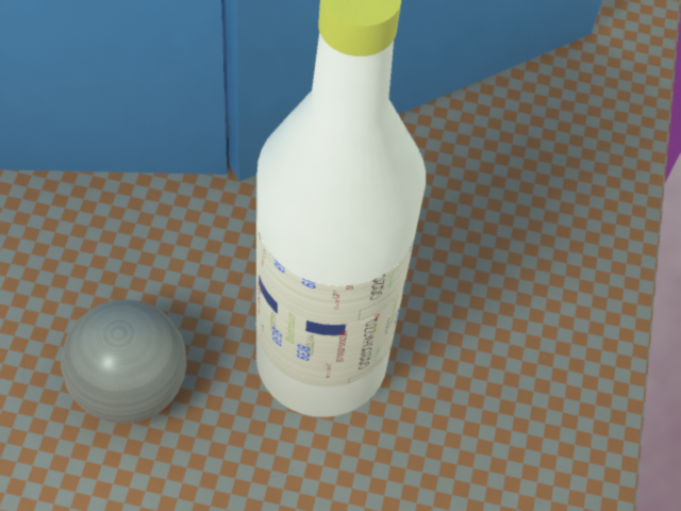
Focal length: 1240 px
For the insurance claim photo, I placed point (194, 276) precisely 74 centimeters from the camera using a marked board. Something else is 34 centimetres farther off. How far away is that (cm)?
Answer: 108
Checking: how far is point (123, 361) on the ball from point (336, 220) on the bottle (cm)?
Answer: 16.9
